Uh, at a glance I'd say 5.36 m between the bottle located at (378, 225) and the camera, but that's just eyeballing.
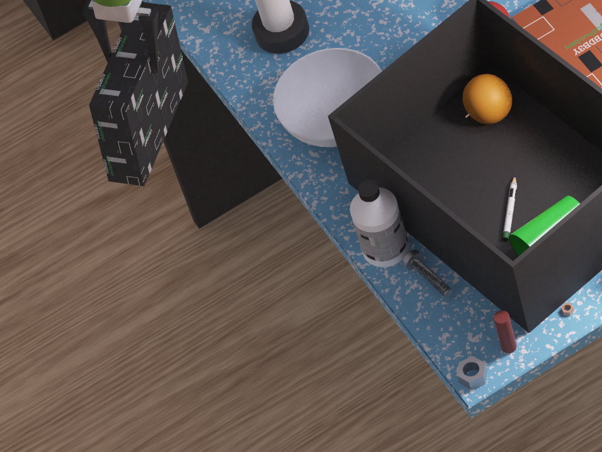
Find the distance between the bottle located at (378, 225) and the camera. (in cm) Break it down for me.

Actual span ~ 6.8 cm
Edges: (356, 229), (400, 216)
Apparent span = sqrt((400 - 356)**2 + (229 - 216)**2) = 46 px
Focal length ~ 3290 px
Depth = focal length * actual span / apparent span = 3290 * 6.8 / 46 = 486.3 cm
